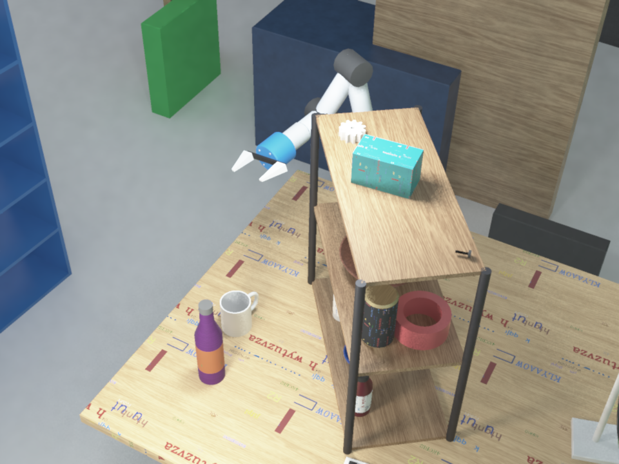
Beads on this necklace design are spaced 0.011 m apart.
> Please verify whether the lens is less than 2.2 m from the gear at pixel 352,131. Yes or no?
yes
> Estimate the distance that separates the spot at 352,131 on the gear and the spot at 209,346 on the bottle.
~0.5 m
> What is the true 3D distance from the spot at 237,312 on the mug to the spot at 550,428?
Around 0.7 m.
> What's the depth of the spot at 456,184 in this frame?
Maybe 3.7 m.
